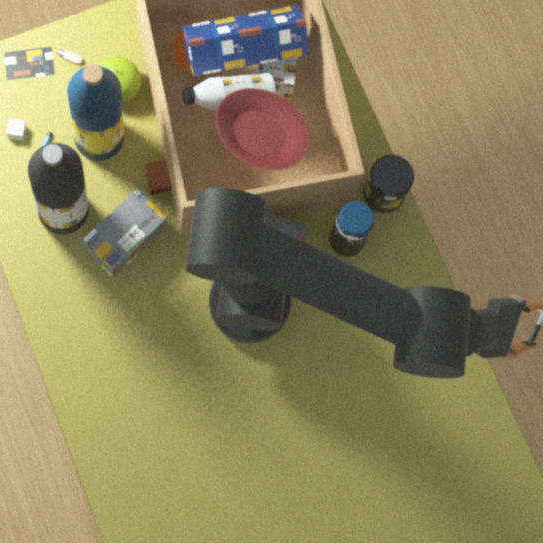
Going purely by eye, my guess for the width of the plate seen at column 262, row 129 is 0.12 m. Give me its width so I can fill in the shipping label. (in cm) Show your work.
Distance: about 262.5 cm
Endpoints: (218, 106), (306, 151)
Size in pixels = sqrt((306 - 218)^2 + (151 - 106)^2) = 99 px
Focal length: about 1590 px
Real size = distance * size in pixels / focal length = 262.5 * 99 / 1590 = 16.3 cm
